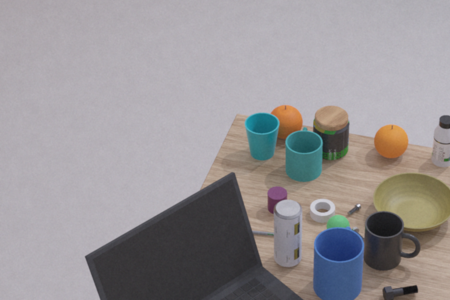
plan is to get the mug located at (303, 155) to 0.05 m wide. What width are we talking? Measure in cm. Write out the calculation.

Distance from the camera ≈ 257.2 cm
Edges: (285, 154), (322, 154)
Size in the image = 322 - 285 = 37 px
Focal length ≈ 1260 px
Physical size = distance from the camera * size in the image / focal length = 257.2 * 37 / 1260 = 7.6 cm
